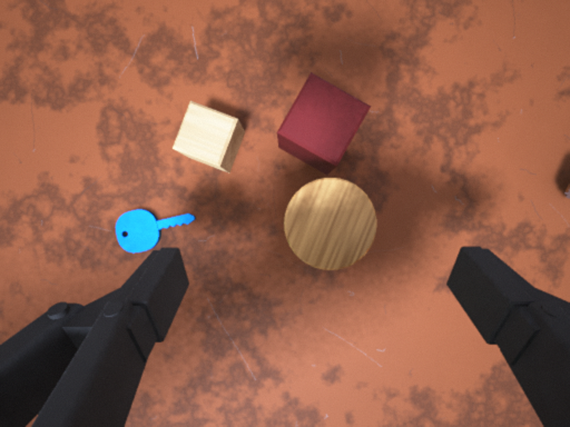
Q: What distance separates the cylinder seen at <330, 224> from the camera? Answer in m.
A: 0.108
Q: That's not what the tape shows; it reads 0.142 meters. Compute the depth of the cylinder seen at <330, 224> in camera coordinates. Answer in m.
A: 0.142
